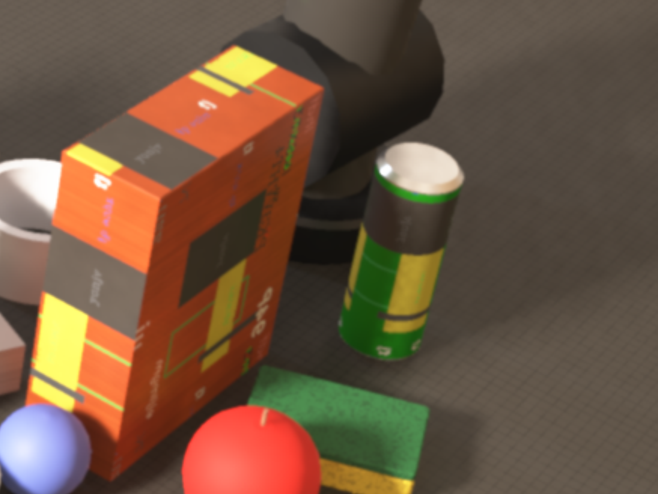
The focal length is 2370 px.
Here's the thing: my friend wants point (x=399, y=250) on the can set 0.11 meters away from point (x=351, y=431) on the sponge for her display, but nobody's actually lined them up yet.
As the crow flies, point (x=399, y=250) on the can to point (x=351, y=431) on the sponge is 0.12 meters.
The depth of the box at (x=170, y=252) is 1.27 meters.
